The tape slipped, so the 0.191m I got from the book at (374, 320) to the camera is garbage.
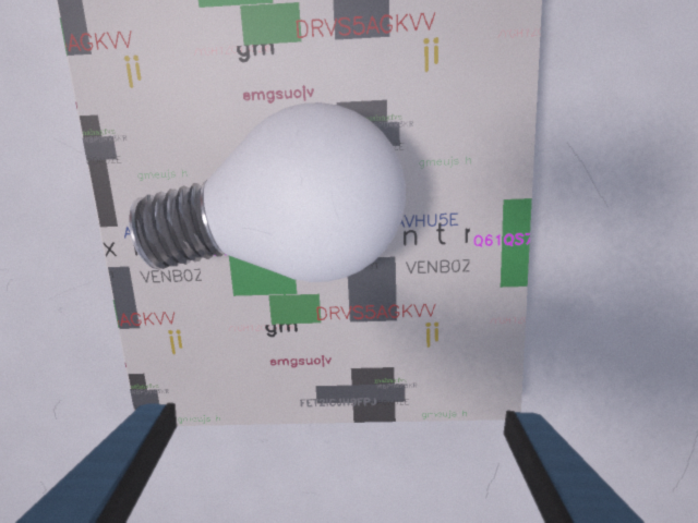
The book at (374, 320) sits 0.211m from the camera.
